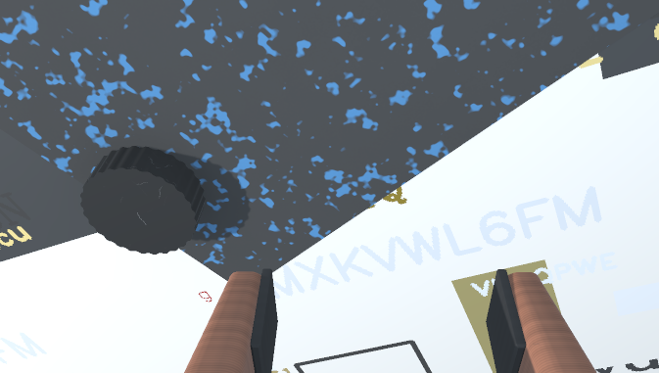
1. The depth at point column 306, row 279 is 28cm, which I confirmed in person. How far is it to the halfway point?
14cm
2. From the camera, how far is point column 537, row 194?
23.7cm
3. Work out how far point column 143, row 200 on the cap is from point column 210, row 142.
3.4cm
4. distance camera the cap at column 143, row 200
23.8cm
